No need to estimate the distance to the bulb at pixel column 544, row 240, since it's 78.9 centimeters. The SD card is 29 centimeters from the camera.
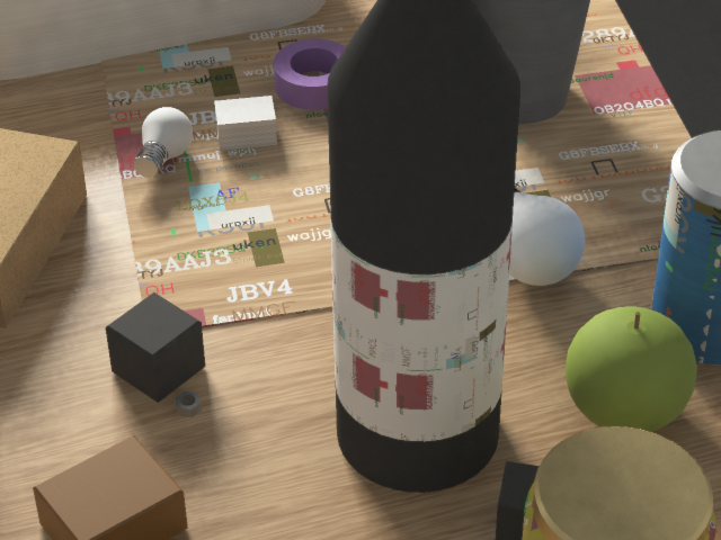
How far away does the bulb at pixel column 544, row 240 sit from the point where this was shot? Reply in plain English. That's given as 78.9 centimeters.
